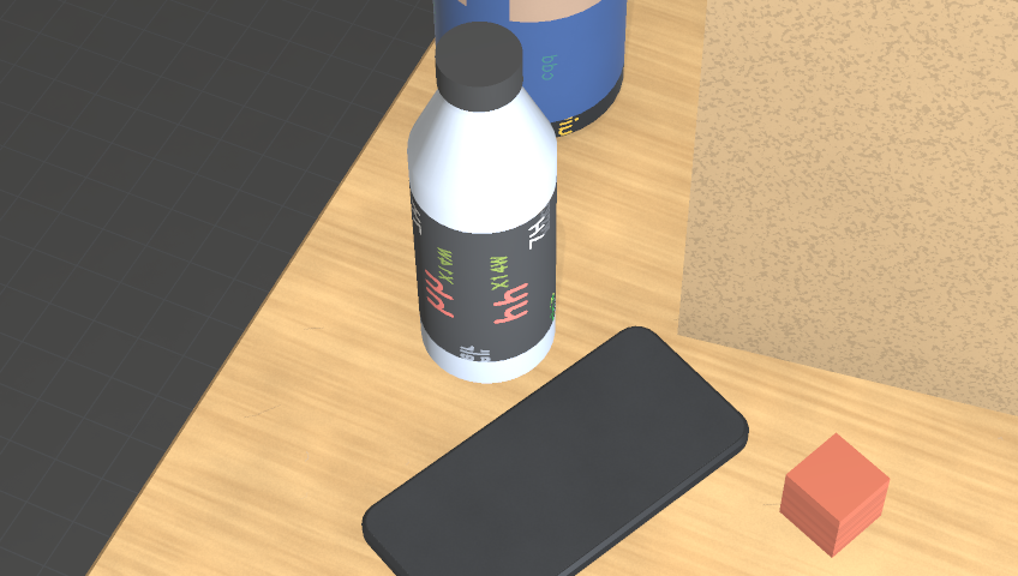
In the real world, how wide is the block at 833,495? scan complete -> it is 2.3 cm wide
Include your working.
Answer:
True size = 2.3 cm (from the question)
There's nothing to calculate: the width is 2.3 cm.
